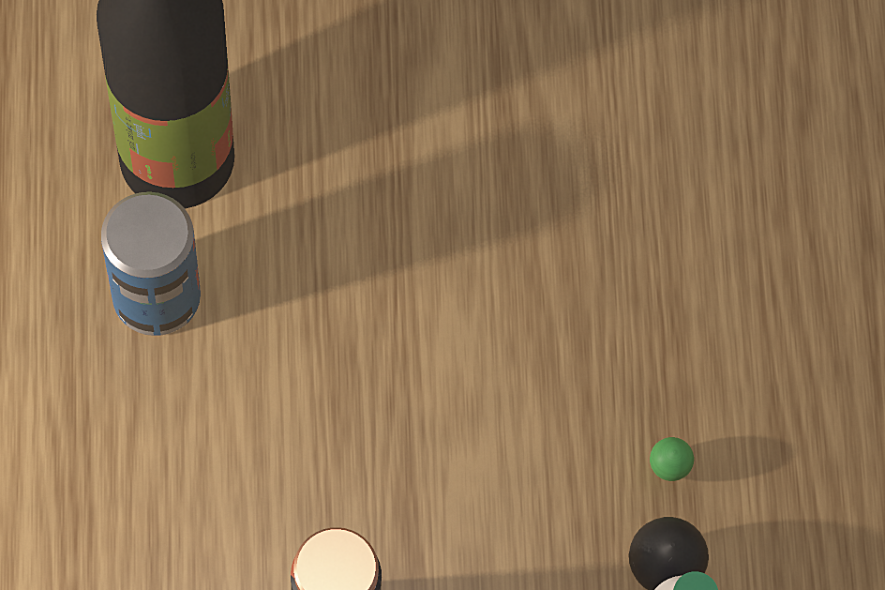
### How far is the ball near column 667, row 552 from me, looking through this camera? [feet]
Approx. 6.9 ft.

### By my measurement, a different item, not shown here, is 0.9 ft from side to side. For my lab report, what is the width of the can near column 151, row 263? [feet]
Approx. 0.2 ft.

